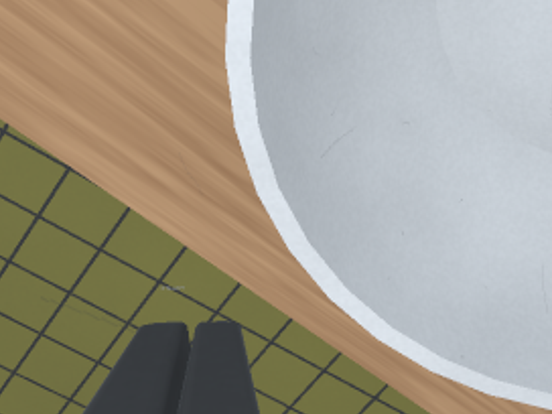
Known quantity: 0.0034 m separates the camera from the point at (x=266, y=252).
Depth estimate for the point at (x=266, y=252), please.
It looks closer to 0.169 m, so I'd double-check that 0.0034 m.

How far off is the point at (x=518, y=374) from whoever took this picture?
Around 0.136 m

